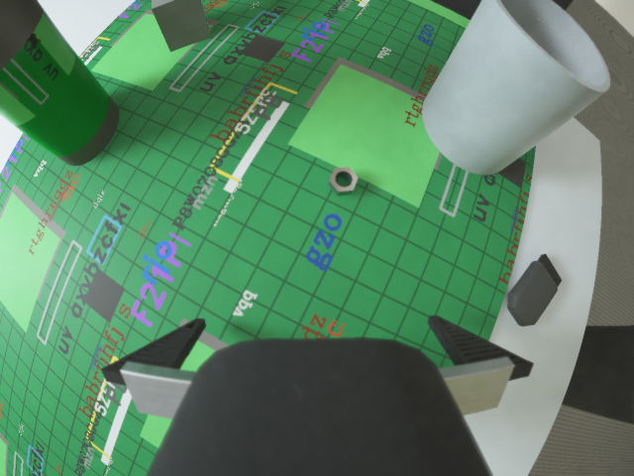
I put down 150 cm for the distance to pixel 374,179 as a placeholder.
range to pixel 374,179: 16 cm
